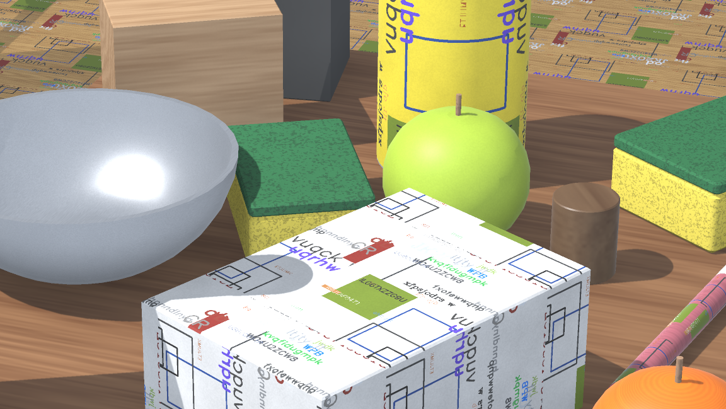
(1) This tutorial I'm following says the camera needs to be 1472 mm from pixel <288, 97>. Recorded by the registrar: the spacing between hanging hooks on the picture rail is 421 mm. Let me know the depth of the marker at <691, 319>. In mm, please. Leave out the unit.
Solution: 1036
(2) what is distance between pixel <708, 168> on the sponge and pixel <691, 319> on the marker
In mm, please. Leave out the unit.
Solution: 104
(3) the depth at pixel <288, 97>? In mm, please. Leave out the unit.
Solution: 1272
